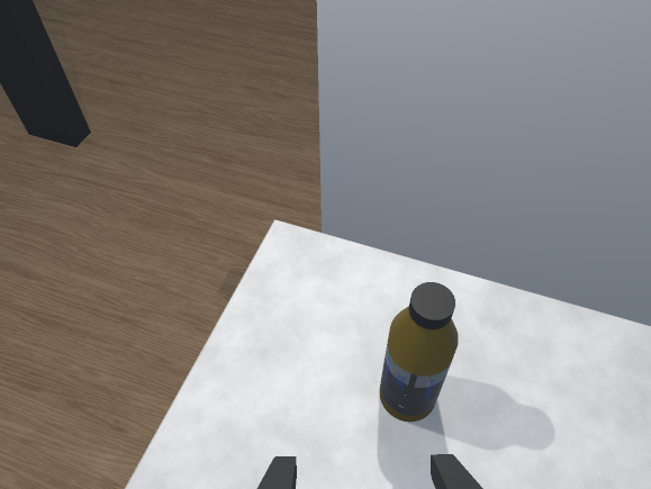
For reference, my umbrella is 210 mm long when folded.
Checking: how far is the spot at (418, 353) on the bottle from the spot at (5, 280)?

About 1454 mm

